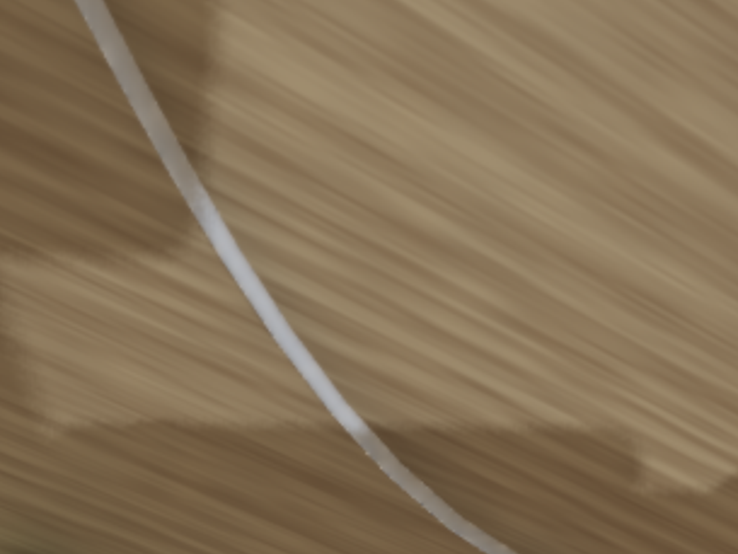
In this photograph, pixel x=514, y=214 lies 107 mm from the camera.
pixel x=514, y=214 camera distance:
107 mm
